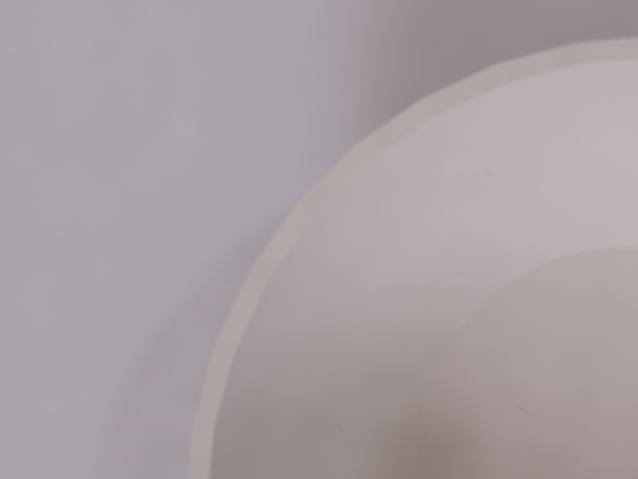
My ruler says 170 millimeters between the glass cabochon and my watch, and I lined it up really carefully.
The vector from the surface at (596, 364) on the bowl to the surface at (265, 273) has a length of 62 millimeters.
